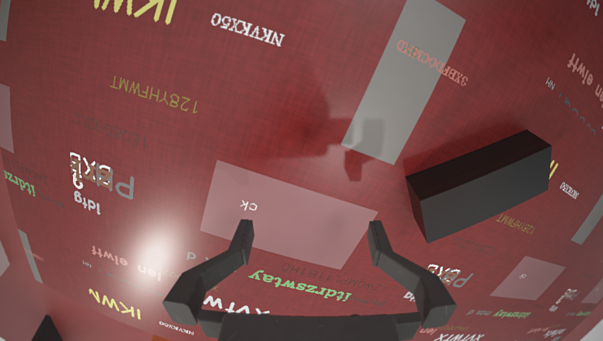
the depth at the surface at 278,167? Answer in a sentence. The range from the camera to the surface at 278,167 is 19 centimetres.
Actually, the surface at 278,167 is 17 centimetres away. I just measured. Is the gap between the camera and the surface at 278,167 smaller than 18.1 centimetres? yes
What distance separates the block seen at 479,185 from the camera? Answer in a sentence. The z-distance from the camera to the block seen at 479,185 is 14.7 centimetres.
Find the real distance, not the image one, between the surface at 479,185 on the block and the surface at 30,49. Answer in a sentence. A string stretched from the surface at 479,185 on the block to the surface at 30,49 would measure 29.4 centimetres.
